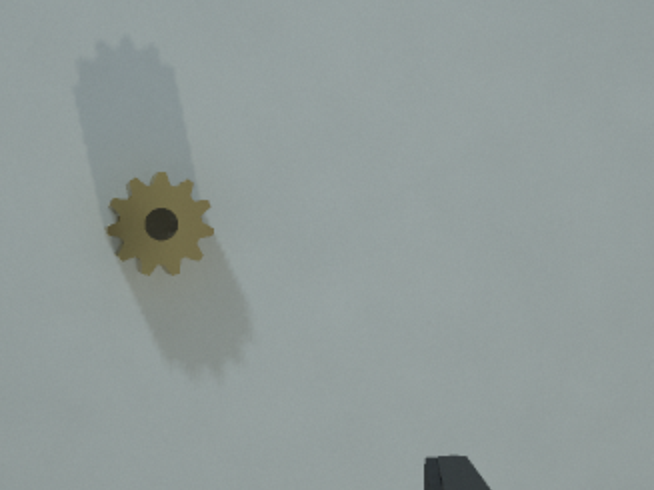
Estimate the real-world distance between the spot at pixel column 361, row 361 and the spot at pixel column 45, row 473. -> 3.4 inches
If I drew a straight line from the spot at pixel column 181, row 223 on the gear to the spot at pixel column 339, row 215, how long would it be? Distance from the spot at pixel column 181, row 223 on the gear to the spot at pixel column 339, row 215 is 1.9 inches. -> 1.9 inches
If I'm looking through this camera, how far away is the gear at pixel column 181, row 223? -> 8.1 inches
